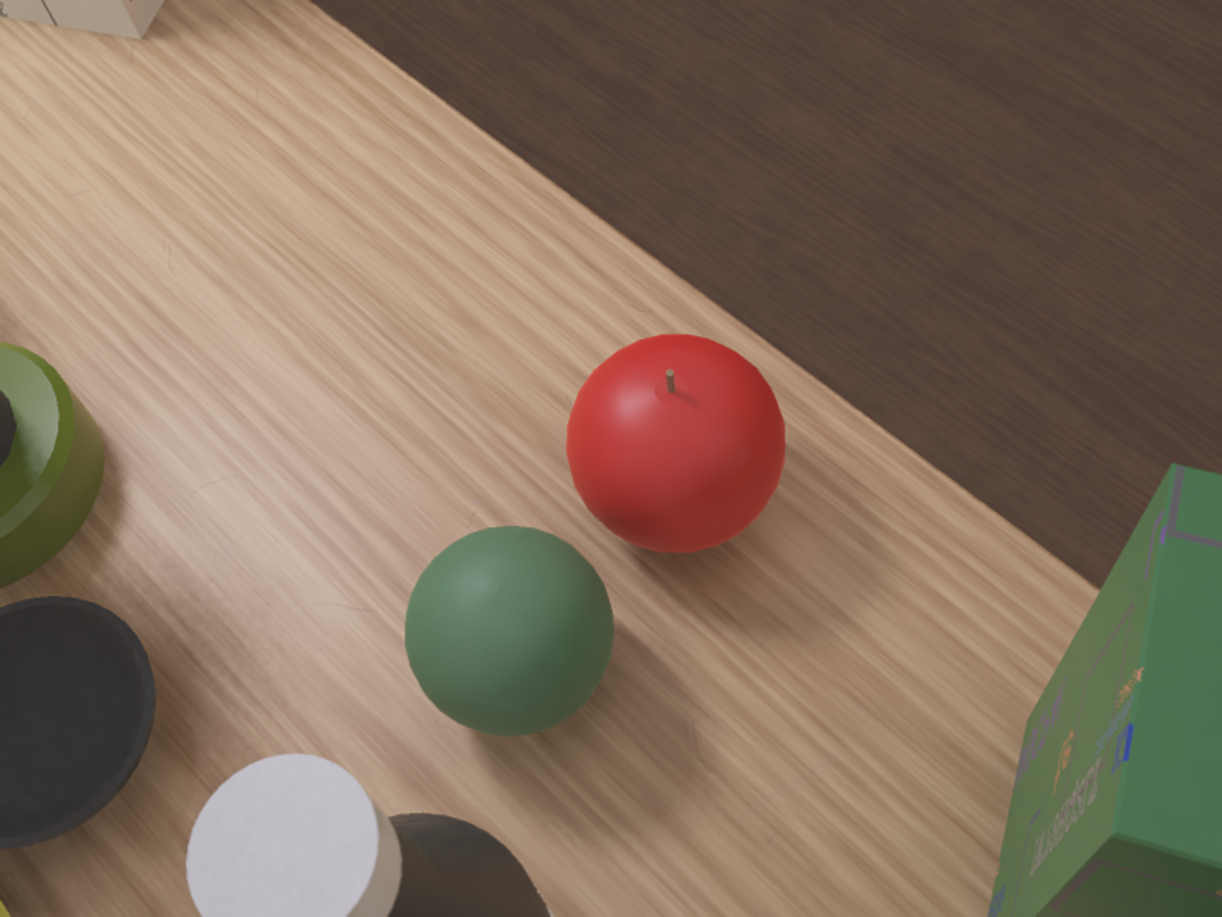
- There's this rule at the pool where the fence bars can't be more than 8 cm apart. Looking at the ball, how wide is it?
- 6.4 cm
